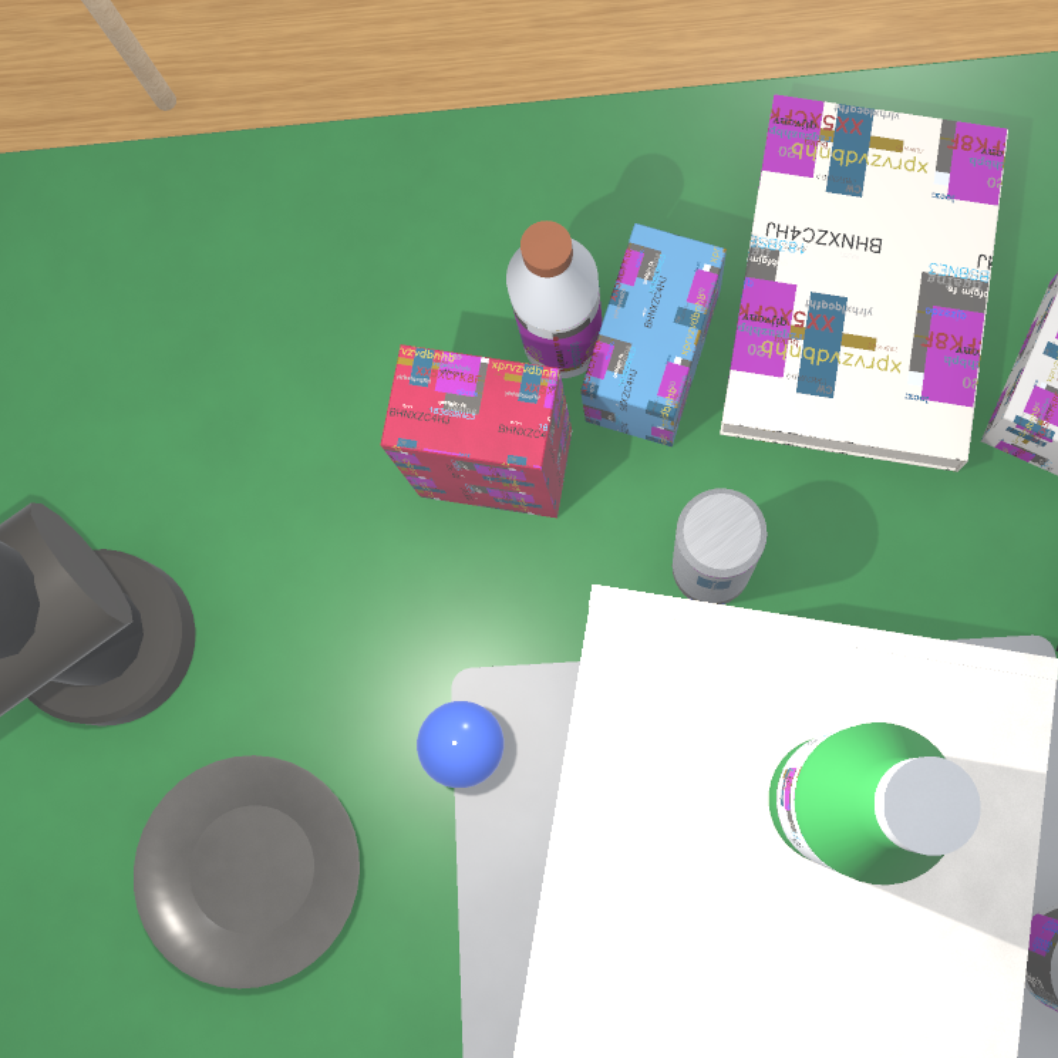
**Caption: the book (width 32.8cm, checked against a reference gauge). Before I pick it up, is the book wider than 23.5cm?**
yes

